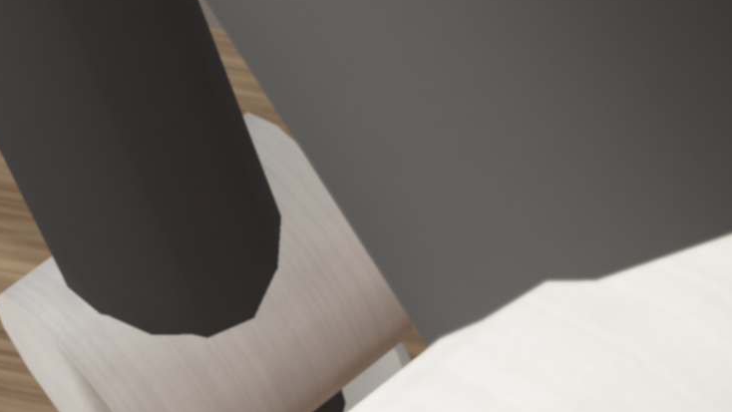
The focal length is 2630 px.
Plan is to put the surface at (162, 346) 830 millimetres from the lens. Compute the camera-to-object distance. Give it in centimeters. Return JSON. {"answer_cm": 87}
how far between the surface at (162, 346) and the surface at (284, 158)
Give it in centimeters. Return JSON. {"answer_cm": 7.9}
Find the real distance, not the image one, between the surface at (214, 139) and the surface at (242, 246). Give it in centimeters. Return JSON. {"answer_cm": 4.8}
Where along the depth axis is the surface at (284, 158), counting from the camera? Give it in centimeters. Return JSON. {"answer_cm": 89.9}
